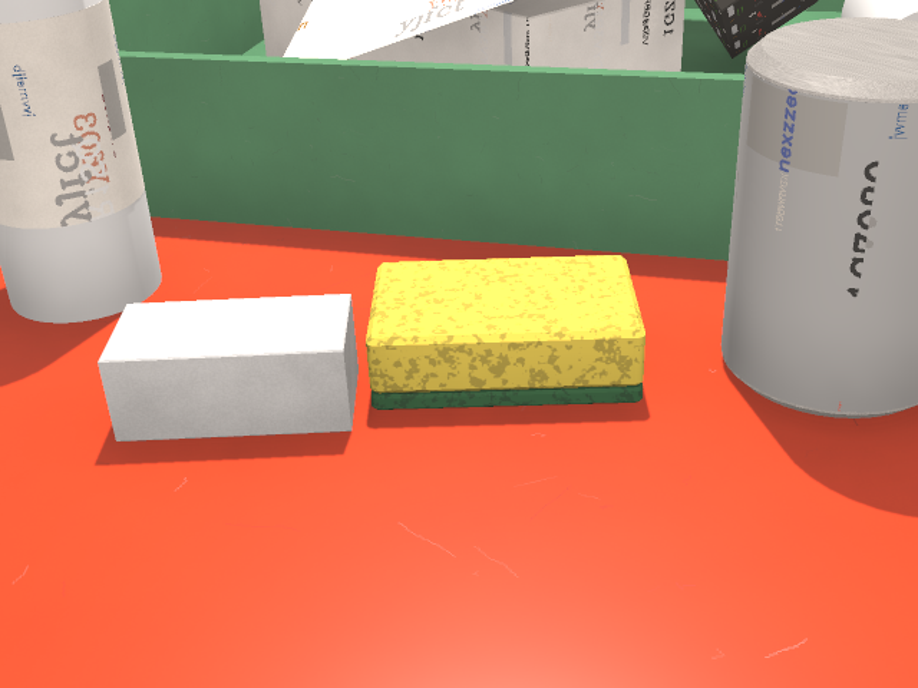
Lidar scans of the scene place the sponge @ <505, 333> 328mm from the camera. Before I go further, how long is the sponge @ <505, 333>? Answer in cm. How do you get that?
Distance ≈ 32.8 cm (your figure)
Edge pixels: (367, 336), (642, 328)
Apparent span = √((642 - 367)² + (336 - 328)²) = 275 px
Focal length ≈ 1130 px
Physical span = distance · apparent span / focal length = 32.8 · 275 / 1130 = 8.0 cm
